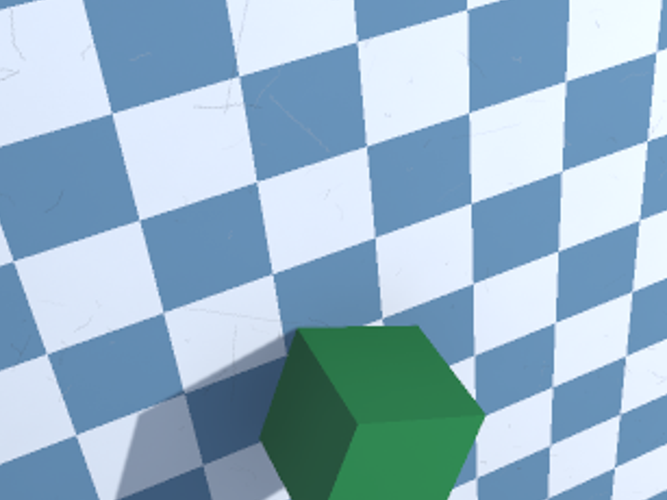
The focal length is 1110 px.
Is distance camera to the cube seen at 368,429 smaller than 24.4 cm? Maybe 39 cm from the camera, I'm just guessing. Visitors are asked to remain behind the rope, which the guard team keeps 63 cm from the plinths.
nope
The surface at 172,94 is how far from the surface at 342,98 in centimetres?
4.9 cm
